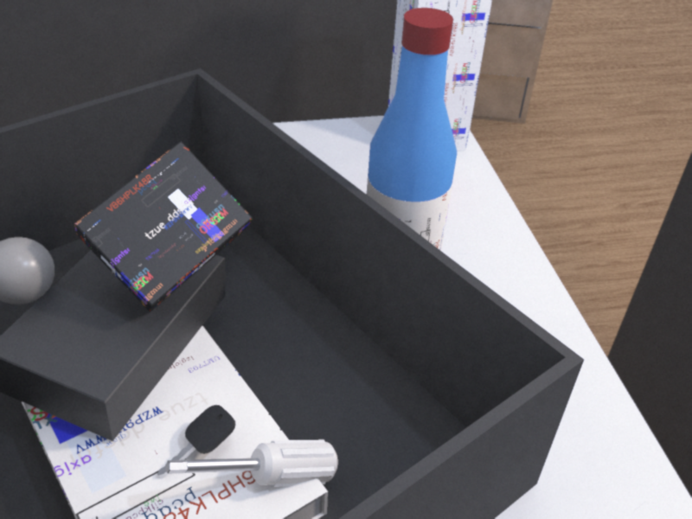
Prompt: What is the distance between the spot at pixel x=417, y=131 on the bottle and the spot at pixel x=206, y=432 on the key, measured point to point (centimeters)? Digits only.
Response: 22.8

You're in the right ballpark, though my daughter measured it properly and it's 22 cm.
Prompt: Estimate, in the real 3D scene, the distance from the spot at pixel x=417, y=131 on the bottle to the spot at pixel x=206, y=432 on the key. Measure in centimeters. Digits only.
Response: 22

